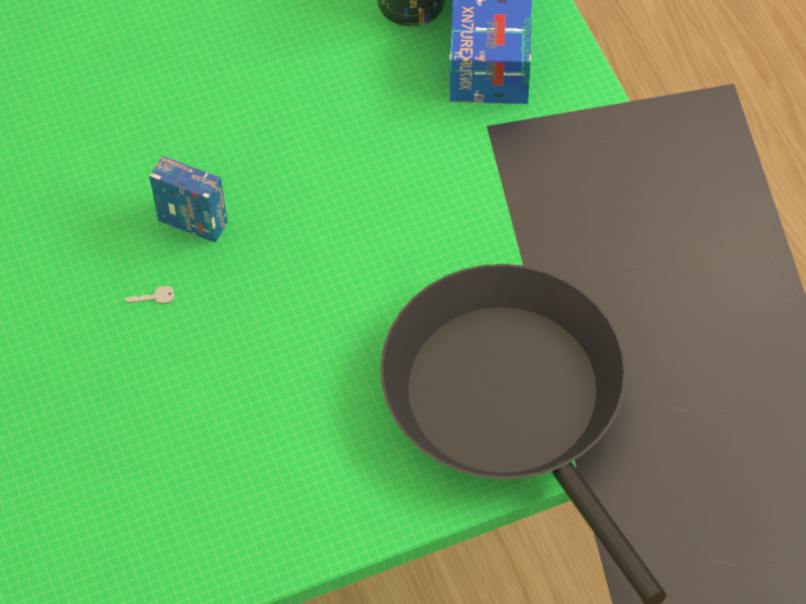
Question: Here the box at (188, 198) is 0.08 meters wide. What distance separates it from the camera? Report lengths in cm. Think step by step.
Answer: Physical span ≈ 8.0 cm, as given
Opposite edges: (151, 185), (226, 213)
Span in the image = sqrt((226 - 151)^2 + (213 - 185)^2) = 80 px
Focal length ≈ 2210 px
Distance from the camera = focal length * physical span / span in the image = 2210 * 8.0 / 80 = 221.0 cm
